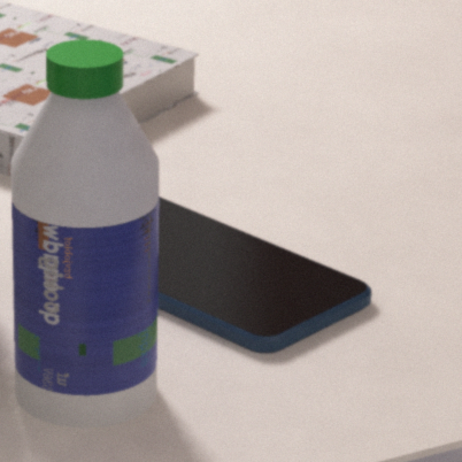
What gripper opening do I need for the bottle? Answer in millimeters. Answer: 58 mm
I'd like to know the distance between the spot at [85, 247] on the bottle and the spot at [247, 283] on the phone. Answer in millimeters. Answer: 152 mm
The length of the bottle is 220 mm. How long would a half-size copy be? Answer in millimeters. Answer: 110 mm
